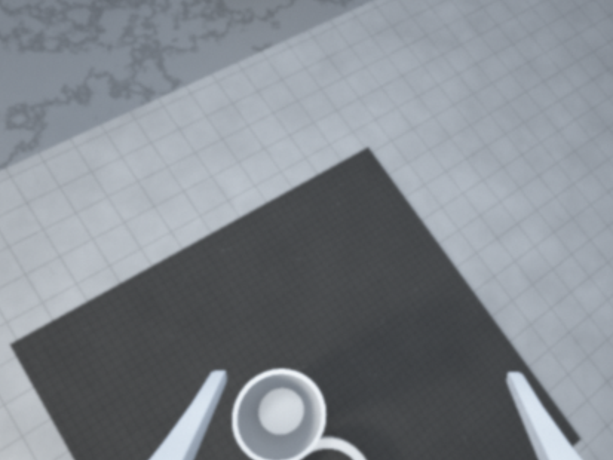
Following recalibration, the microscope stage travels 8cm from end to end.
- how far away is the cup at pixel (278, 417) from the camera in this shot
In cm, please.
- 46.3cm
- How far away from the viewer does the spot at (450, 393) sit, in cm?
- 47.9cm
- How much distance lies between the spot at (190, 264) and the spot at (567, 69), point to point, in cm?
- 59.1cm
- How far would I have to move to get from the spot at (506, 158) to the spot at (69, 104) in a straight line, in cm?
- 148.9cm
